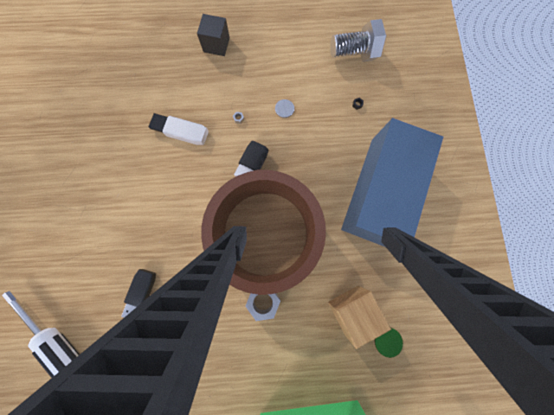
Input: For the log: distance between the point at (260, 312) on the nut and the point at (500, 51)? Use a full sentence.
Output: Measured point to point, the point at (260, 312) on the nut and the point at (500, 51) are 1.74 m apart.
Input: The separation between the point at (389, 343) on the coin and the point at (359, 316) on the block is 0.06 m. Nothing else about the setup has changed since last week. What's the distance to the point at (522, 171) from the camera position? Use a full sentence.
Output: Measured from the camera, the point at (522, 171) is 1.2 m away.
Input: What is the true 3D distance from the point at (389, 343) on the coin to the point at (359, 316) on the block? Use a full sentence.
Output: Measured in 3D, the distance from the point at (389, 343) on the coin to the point at (359, 316) on the block is 0.06 m.
